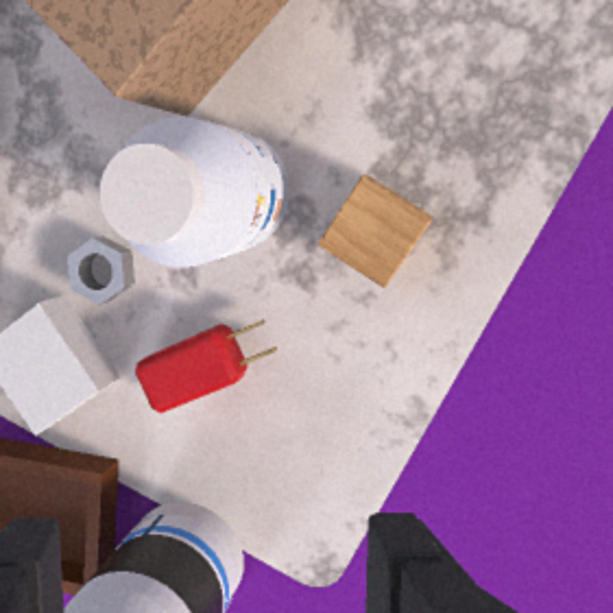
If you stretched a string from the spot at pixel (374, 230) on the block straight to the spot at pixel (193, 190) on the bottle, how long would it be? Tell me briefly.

They're about 0.09 meters apart.

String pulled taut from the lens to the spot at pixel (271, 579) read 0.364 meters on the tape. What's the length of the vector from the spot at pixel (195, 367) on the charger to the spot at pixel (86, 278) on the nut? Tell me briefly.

0.068 meters

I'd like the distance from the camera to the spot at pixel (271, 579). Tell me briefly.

That's given as 0.364 meters.

